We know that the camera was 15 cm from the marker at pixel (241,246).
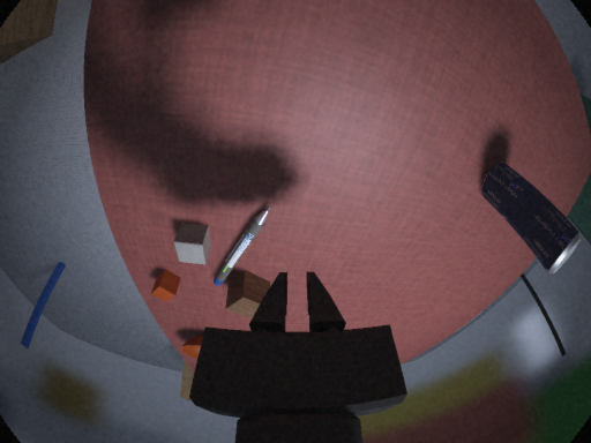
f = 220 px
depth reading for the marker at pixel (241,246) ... 15 cm
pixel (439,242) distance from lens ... 18.3 cm
